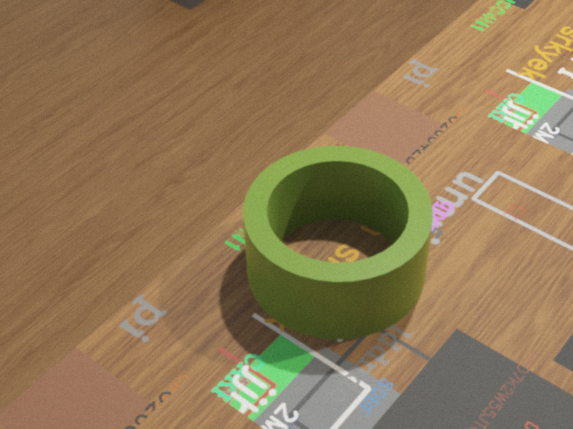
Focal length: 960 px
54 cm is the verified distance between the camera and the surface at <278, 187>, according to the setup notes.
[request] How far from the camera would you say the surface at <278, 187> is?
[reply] It's 54 cm away.
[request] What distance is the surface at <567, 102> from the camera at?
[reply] 65.6 cm.
